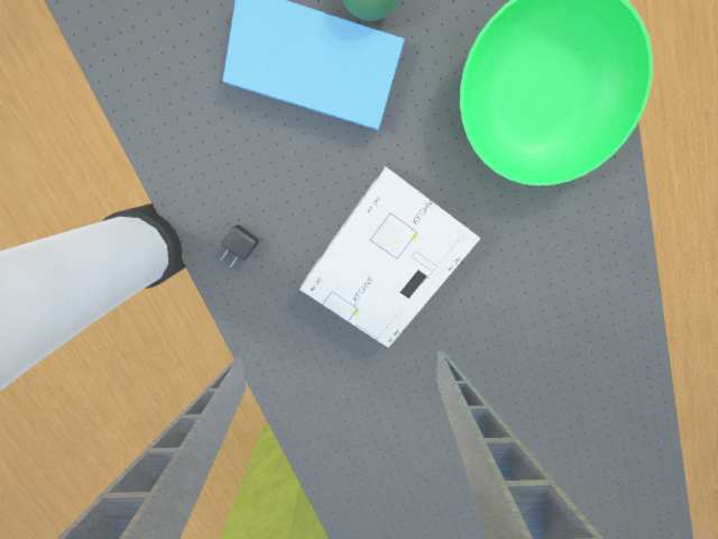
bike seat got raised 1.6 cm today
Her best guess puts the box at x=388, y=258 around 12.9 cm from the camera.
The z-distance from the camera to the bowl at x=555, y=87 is 36.2 cm.
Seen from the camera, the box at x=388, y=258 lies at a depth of 38.9 cm.
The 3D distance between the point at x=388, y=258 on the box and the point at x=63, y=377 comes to 168.5 cm.
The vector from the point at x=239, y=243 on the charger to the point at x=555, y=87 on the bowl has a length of 35.8 cm.
